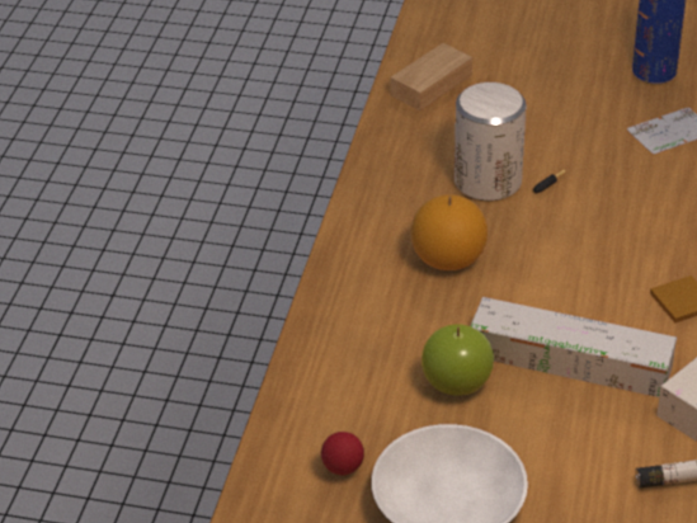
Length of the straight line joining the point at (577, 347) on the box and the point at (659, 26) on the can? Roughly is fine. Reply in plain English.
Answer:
About 0.5 m apart.
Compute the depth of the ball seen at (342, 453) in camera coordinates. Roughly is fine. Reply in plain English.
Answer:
The camera is 1.5 m from the ball seen at (342, 453).
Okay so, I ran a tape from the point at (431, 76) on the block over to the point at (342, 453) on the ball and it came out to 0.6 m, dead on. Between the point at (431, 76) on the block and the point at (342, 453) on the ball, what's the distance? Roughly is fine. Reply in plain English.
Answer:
No need to estimate: it's 0.6 m.
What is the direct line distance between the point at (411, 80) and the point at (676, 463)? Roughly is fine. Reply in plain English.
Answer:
It comes to 0.6 m.
